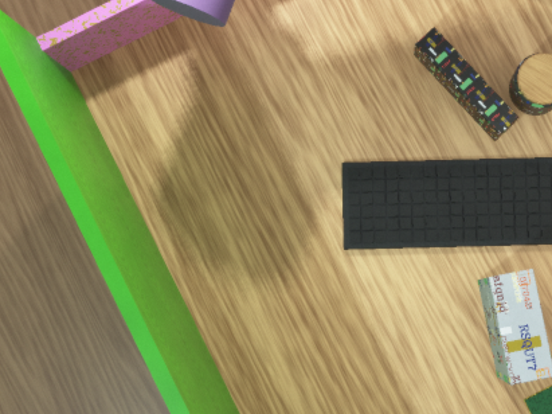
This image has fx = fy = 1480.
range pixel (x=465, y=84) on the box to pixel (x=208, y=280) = 0.48 m
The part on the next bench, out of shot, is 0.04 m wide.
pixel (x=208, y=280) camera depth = 2.21 m
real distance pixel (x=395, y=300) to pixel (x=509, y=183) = 0.24 m
